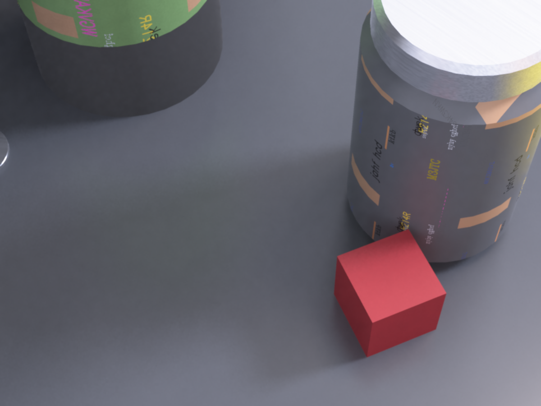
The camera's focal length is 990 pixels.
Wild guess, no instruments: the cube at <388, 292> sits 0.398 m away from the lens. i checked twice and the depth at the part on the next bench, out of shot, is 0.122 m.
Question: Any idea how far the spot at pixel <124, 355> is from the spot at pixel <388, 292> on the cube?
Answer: Around 0.09 m.

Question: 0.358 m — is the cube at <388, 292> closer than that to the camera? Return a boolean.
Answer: true

